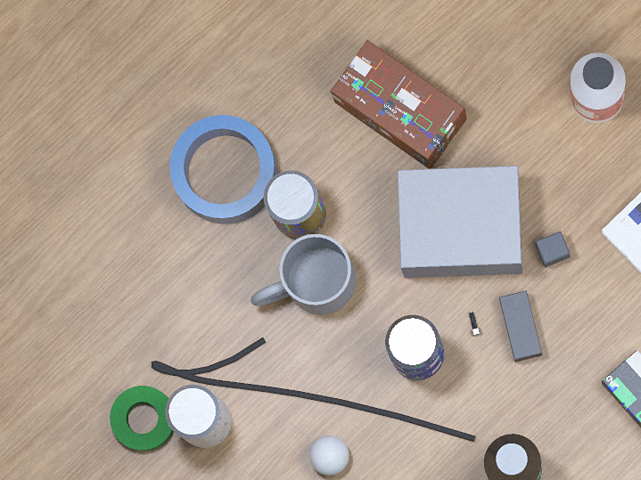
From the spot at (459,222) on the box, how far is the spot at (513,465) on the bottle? 0.26 m
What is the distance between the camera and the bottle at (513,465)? 3.63 m
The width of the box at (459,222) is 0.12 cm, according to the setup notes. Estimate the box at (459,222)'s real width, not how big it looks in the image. I think there's been a mix-up: it looks like 0.12 m, not 0.12 cm.
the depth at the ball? 3.76 m
